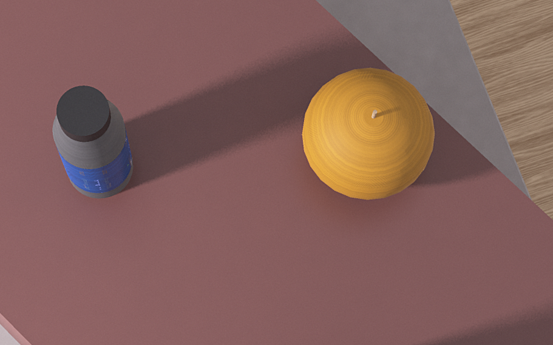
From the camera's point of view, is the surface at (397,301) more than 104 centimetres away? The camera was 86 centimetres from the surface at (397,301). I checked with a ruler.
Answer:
No
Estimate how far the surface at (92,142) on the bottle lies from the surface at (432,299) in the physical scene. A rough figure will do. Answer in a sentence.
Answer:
It comes to 21 centimetres.
